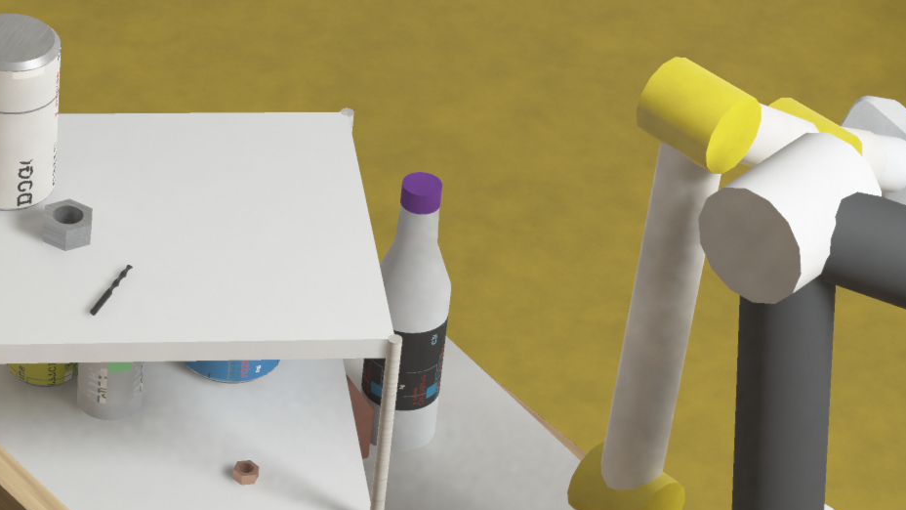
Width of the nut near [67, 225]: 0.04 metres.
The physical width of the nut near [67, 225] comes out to 0.04 metres.
